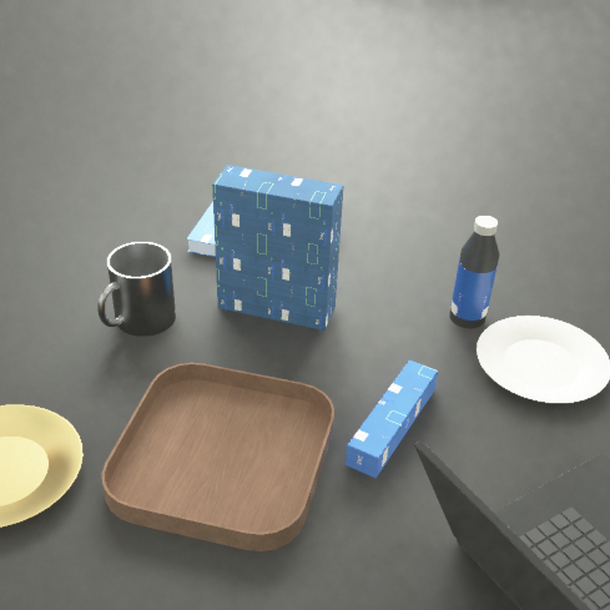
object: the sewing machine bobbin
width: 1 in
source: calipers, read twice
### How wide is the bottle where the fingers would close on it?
2 in

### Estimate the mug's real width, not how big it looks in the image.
4 in

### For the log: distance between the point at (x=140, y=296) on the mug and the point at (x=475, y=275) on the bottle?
18 in

